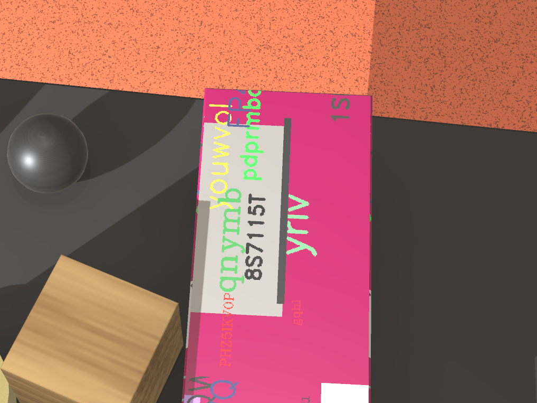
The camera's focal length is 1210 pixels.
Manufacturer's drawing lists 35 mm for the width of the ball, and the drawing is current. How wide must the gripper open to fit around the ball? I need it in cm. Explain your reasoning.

Real size = 3.5 cm (your figure)
No estimate is needed, so the answer is 3.5 cm.
